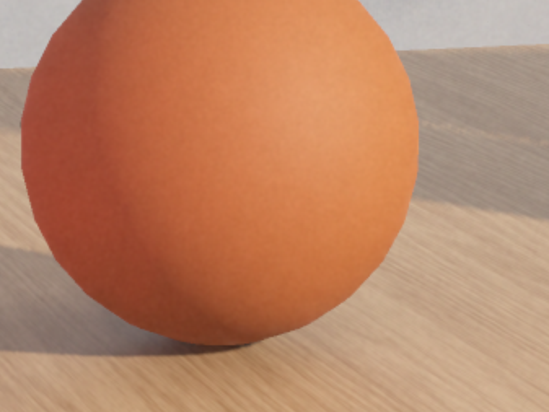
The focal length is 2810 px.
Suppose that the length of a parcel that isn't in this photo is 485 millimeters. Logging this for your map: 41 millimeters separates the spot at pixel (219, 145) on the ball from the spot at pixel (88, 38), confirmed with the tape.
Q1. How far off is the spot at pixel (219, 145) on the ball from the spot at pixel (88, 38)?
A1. The answer is 41 millimeters.

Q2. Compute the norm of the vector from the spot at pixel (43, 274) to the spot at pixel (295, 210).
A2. I get 125 millimeters.

